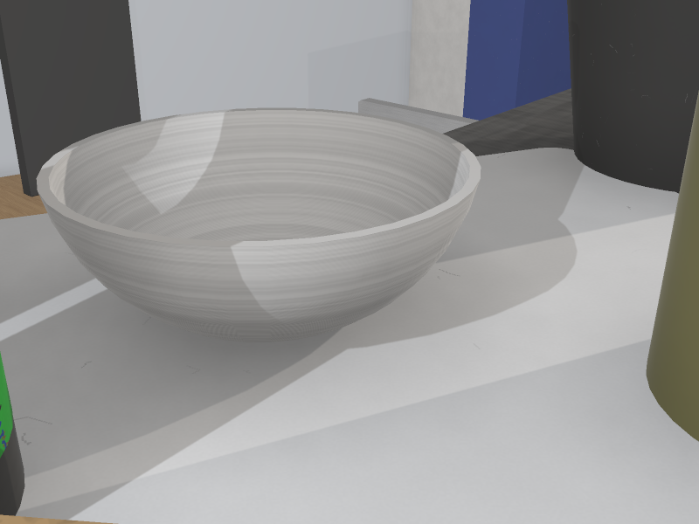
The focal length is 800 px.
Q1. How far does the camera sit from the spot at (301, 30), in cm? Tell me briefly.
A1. 356.3 centimeters or so.

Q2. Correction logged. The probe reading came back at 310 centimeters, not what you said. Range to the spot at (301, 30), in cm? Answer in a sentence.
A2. The camera is 310 centimeters from the spot at (301, 30).

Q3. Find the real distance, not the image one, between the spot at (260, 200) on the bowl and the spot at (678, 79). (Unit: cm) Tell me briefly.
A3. Straight line: 14.5 centimeters.

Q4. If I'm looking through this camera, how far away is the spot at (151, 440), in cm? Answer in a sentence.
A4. The camera is 15.5 centimeters from the spot at (151, 440).

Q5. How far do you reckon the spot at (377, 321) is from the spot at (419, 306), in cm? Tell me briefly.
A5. 1.4 centimeters

